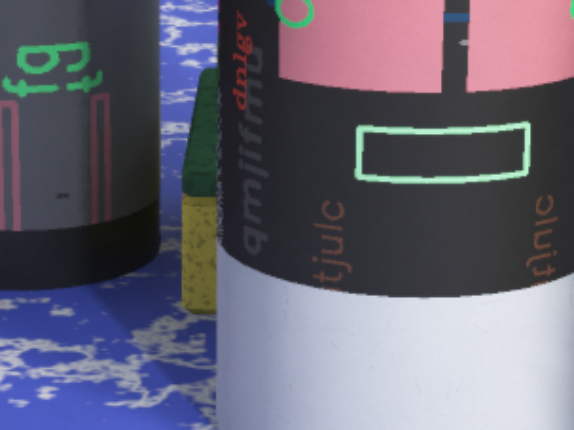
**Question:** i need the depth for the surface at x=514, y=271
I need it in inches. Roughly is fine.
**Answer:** 18 inches

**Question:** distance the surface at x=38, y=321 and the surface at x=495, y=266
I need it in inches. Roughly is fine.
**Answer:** 5 inches

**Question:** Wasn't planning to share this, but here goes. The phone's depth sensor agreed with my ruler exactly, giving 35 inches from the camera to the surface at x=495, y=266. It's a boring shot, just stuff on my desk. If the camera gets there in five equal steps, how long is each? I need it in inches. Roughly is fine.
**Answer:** 7 inches

